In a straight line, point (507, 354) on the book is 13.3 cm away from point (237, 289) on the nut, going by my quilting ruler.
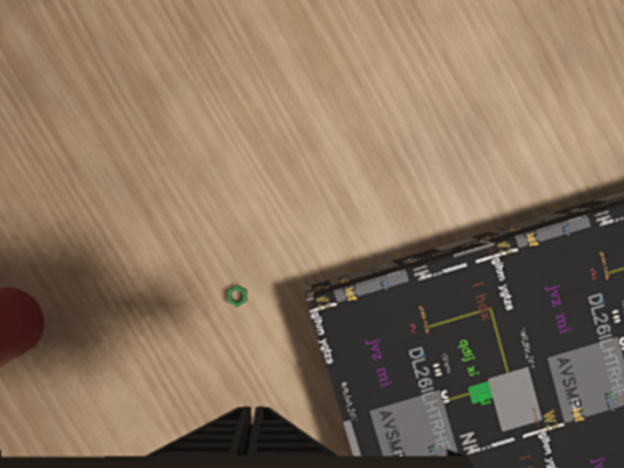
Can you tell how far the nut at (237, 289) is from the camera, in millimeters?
259

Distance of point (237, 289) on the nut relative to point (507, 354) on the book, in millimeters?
133

